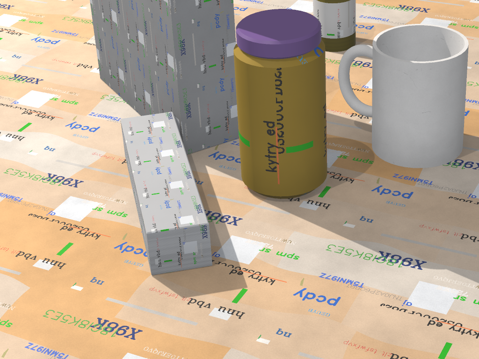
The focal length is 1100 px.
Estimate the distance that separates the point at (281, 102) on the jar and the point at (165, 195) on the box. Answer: About 11.3 centimetres.
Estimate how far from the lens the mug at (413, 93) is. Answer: About 88.8 centimetres.
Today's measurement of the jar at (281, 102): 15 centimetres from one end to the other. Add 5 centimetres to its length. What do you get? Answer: 20 centimetres.
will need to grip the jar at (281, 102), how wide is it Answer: About 6.9 centimetres.
